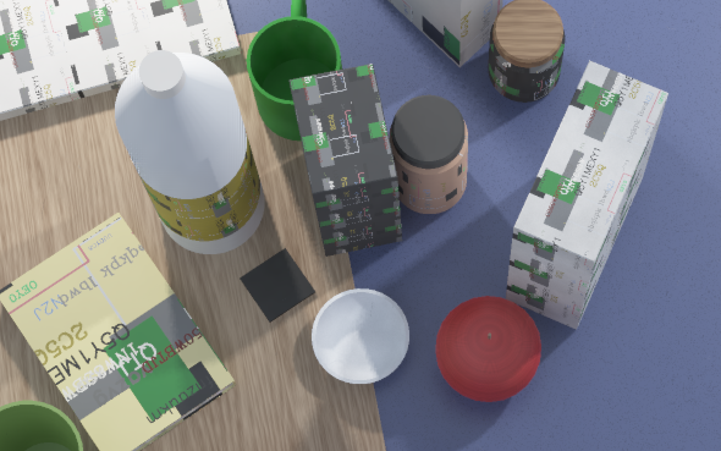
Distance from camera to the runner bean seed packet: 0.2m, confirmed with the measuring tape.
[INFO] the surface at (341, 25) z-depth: 1.7m
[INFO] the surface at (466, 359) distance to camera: 1.6m
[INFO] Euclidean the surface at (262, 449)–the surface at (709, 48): 0.5m
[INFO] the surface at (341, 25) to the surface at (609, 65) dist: 0.2m
